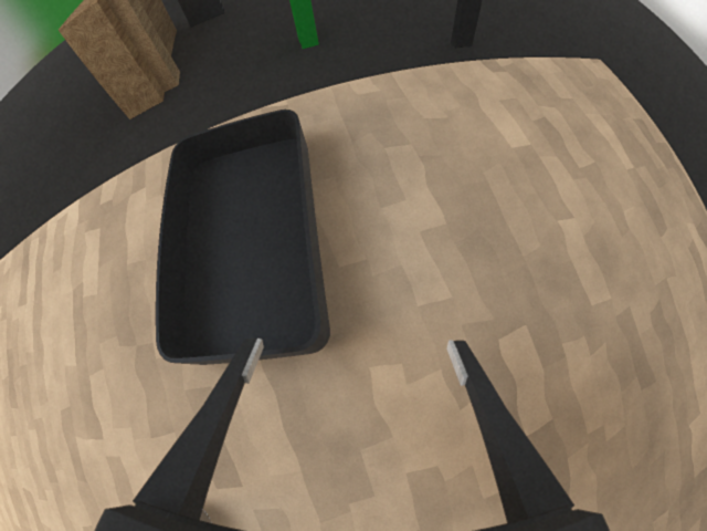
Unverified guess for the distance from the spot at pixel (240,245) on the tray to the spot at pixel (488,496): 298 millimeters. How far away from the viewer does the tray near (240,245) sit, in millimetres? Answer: 189 millimeters
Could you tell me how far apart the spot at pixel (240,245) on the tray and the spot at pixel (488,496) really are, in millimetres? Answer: 215 millimeters
